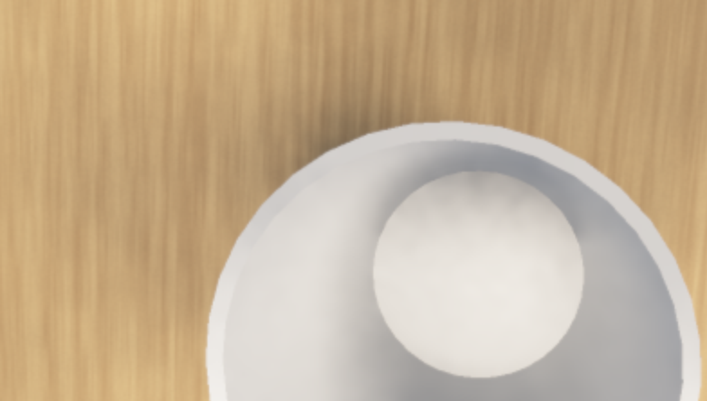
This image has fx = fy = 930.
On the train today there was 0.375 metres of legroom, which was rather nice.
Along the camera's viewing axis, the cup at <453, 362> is 0.245 metres out.
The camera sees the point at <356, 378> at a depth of 0.218 metres.
